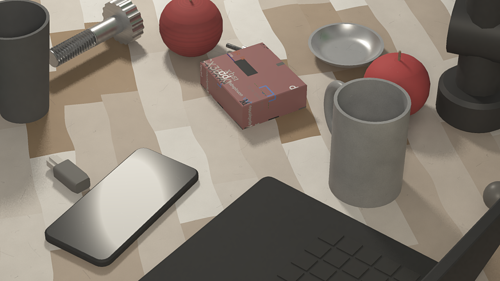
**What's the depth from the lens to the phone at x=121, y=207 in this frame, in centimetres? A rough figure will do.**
~106 cm

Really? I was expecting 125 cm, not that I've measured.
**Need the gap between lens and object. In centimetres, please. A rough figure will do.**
~106 cm

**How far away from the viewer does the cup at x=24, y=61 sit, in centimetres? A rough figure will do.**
~111 cm

